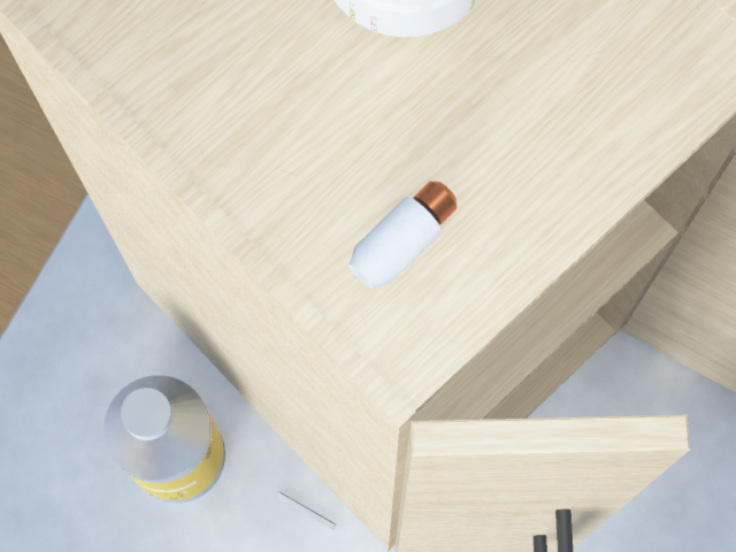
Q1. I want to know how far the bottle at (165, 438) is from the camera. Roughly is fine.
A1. about 0.99 m

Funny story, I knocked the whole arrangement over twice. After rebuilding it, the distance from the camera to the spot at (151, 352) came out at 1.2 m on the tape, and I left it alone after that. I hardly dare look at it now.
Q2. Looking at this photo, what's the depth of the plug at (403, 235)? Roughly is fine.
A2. about 0.66 m

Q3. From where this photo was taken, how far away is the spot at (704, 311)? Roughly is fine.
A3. about 1.06 m

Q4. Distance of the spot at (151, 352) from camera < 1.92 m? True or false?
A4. true

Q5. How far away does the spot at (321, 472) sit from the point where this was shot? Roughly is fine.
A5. about 1.12 m

